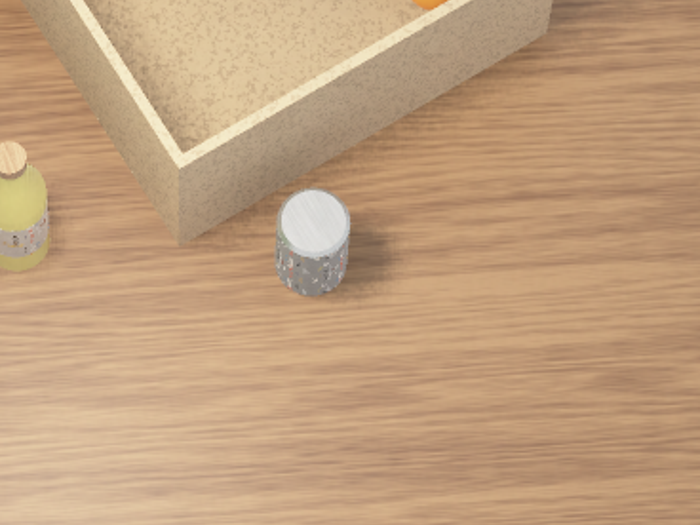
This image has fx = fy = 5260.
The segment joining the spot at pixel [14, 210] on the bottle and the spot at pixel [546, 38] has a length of 0.56 m.
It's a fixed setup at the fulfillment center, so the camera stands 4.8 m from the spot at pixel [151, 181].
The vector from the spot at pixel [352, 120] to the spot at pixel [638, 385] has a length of 0.36 m.
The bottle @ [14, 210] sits 4.69 m from the camera.
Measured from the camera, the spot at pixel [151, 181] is 4.8 m away.
